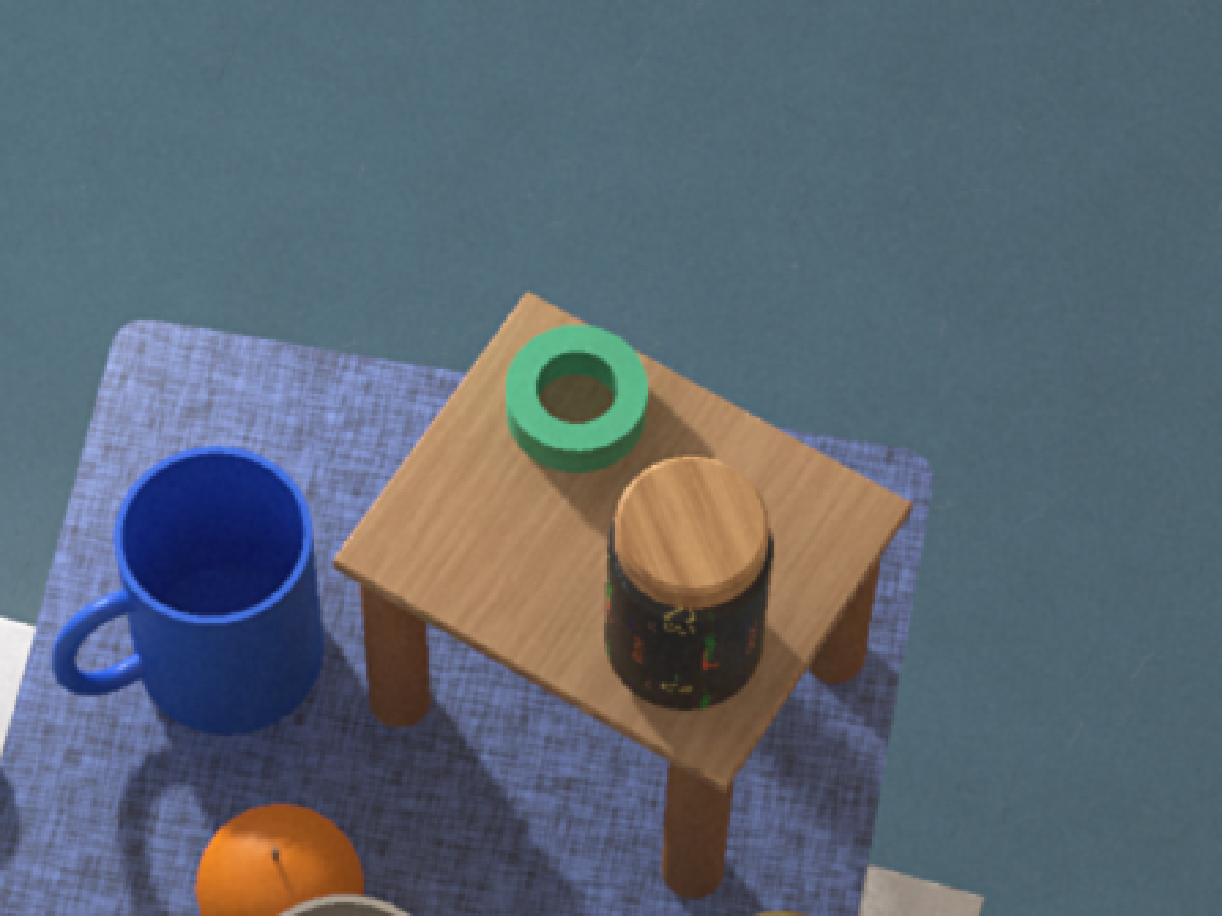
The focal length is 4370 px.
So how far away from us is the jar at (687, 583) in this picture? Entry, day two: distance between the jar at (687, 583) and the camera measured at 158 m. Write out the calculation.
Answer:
158 m can't be right, so I'll go by the picture.
Physical size: about 5.8 cm
Opposite edges: (609, 580), (770, 587)
Size in pixels = sqrt((770 - 609)^2 + (587 - 580)^2) = 161 px
Depth = focal length * physical size / size in pixels = 4370 * 5.8 / 161 = 157.4 cm
